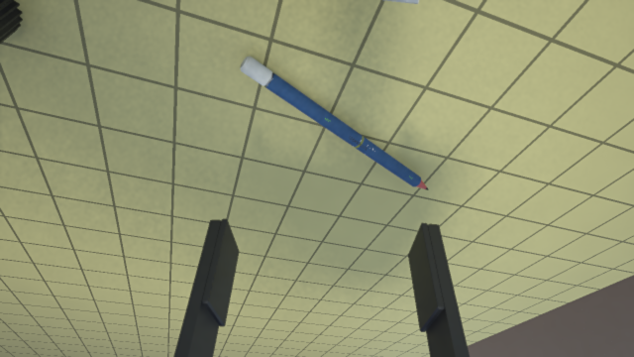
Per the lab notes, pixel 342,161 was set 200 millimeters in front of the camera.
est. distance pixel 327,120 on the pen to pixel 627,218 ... 237 millimeters
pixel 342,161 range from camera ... 200 millimeters
